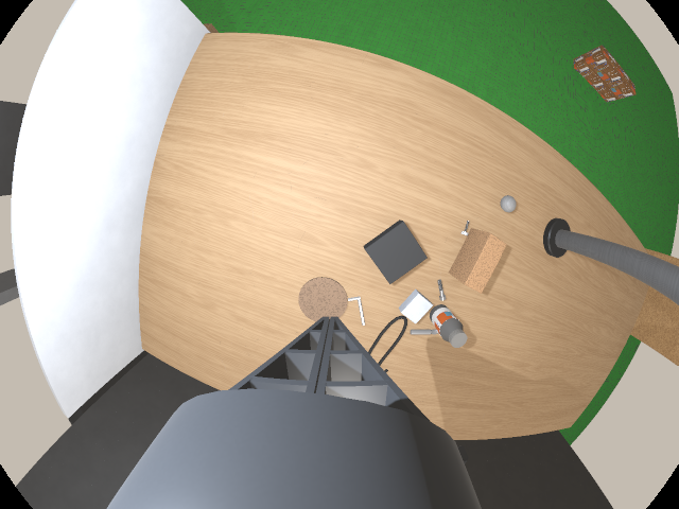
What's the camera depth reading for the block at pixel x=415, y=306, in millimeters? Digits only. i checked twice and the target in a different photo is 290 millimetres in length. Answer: 437
